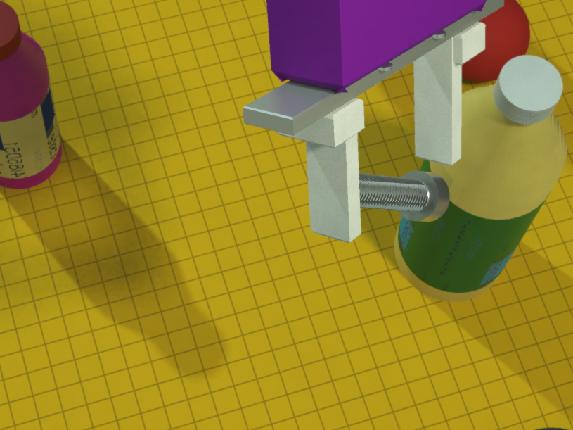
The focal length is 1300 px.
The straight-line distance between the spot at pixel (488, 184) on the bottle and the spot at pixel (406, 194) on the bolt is 19 cm.
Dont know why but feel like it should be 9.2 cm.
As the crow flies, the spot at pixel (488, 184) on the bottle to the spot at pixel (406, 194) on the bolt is 19 cm.
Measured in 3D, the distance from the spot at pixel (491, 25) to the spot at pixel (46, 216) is 29.4 cm.
